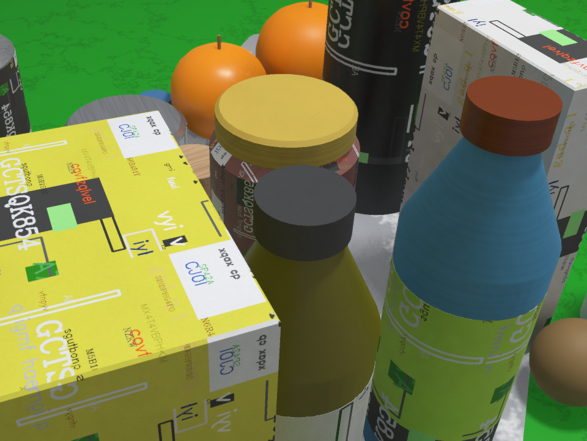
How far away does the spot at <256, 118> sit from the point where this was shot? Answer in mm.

313

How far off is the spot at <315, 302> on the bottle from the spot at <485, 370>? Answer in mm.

95

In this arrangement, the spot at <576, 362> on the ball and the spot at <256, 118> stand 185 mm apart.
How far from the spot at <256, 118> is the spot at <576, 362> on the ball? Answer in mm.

185

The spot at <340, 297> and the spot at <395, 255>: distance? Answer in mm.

64

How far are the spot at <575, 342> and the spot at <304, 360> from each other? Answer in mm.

179

